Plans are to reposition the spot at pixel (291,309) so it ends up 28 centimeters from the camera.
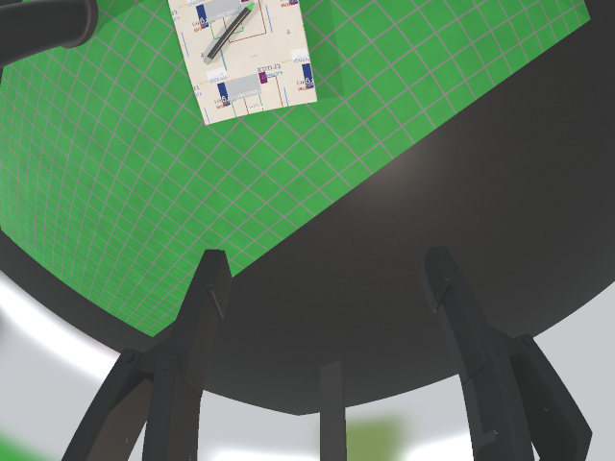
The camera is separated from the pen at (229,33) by 24 centimeters.
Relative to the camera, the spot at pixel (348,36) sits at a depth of 27 centimeters.
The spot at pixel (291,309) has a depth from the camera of 202 centimeters.
